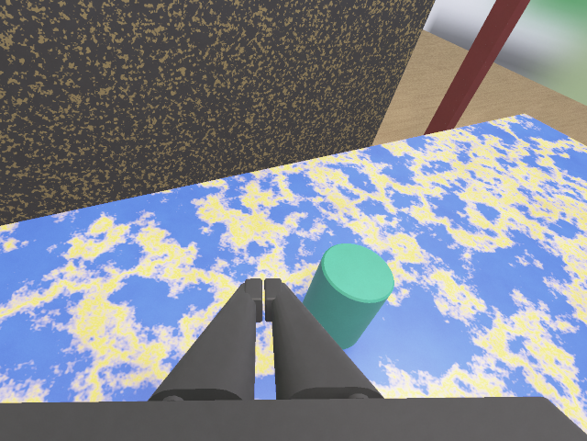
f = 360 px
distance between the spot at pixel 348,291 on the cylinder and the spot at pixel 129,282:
171 millimetres
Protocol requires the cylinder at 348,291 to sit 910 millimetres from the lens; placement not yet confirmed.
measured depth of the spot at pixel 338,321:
256 millimetres
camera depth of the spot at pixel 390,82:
968 millimetres
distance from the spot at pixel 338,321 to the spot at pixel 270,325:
58 millimetres
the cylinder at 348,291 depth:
240 millimetres
